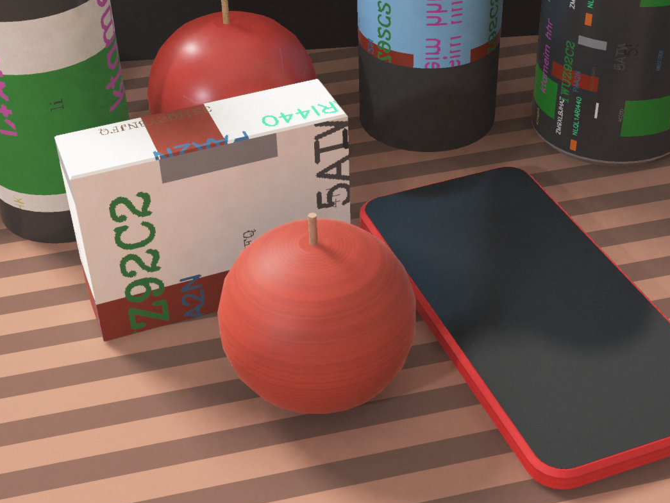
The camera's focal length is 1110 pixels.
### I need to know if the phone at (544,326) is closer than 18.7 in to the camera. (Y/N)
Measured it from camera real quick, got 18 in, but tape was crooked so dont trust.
Y

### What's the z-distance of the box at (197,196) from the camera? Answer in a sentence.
The distance between the lens and the box at (197,196) is 14.2 in.

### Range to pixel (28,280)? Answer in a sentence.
Relative to the camera, pixel (28,280) sits at a depth of 16.1 in.

